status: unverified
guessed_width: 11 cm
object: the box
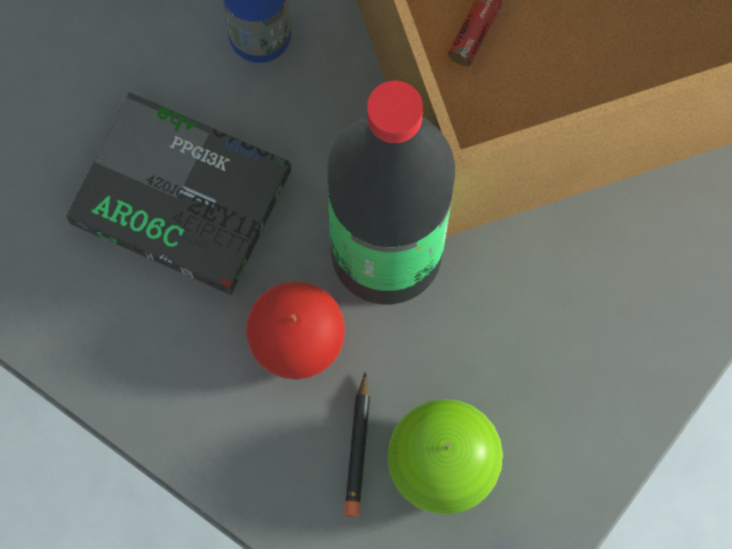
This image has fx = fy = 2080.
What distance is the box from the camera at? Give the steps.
Real span ≈ 12.3 cm
Edges: (96, 156), (262, 229)
Span in the image = √((262 - 96)² + (229 - 156)²) = 181 px
Depth = focal length · real span / span in the image = 2080 · 12.3 / 181 = 141.3 cm
